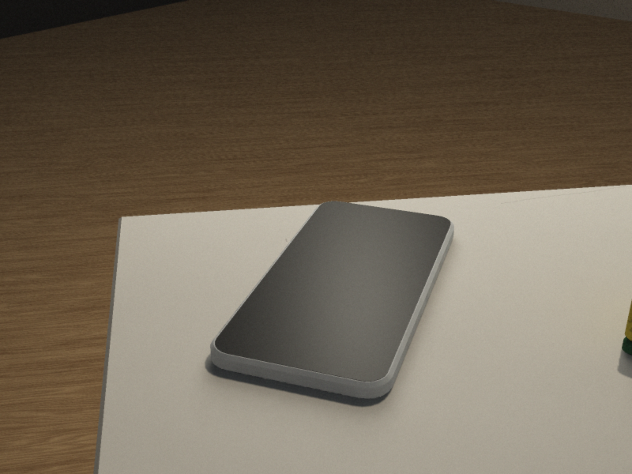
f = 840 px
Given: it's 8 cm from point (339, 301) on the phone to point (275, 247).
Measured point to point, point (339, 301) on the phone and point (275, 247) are 8 cm apart.
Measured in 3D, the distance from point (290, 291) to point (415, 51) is 316 cm.
